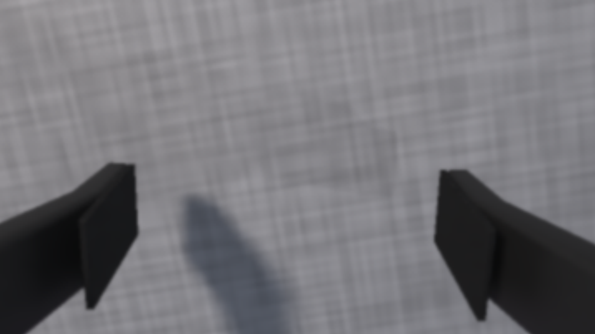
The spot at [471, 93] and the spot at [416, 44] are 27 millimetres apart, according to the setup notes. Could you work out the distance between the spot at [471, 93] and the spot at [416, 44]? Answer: 27 millimetres
